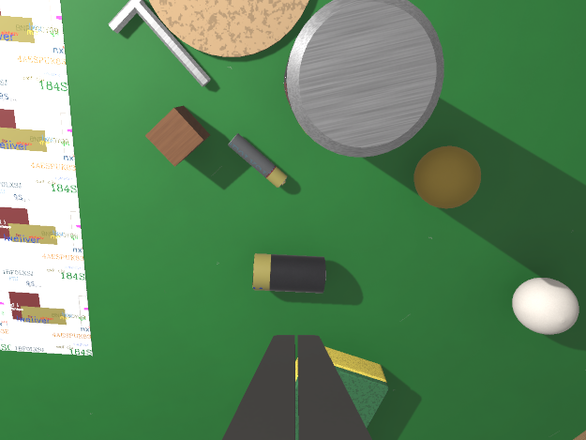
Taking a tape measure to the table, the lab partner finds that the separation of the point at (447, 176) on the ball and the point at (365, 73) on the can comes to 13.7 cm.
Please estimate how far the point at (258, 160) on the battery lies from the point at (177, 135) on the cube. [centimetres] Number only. 5.5
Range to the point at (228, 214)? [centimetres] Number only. 29.7
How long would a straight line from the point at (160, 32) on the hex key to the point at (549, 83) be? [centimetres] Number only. 25.7
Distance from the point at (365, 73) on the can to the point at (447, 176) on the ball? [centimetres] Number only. 13.7
